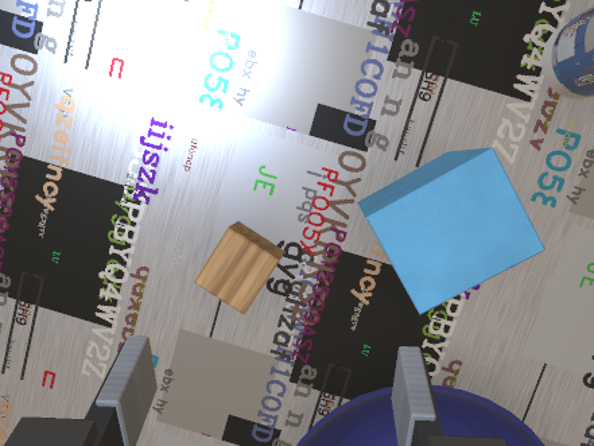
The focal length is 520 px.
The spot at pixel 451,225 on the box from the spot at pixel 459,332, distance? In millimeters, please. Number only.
130

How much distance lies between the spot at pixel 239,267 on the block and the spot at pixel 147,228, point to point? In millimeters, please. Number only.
79

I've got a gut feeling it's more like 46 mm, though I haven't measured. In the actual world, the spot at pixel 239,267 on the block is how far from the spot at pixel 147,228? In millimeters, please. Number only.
79

